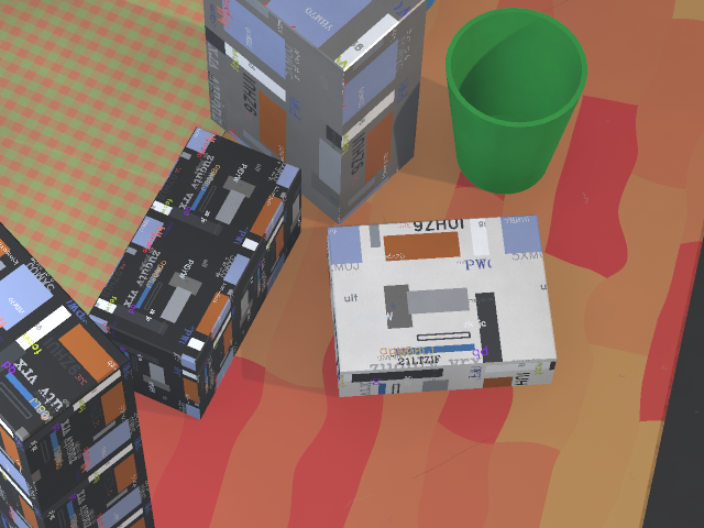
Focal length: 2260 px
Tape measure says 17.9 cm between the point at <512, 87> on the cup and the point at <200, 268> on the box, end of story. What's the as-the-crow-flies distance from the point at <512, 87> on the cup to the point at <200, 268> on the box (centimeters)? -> 17.9 cm
